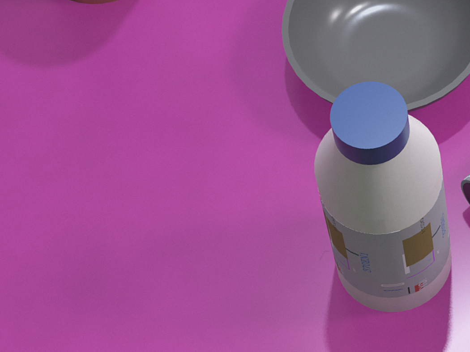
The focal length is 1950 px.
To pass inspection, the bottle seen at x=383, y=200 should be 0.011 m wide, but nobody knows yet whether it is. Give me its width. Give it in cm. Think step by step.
Depth: about 78.9 cm
Edge pixels: (323, 209), (443, 183)
Apparent size = sqrt((443 - 323)^2 + (209 - 183)^2) = 123 px
Actual size = depth * apparent size / focal length = 78.9 * 123 / 1950 = 5.0 cm
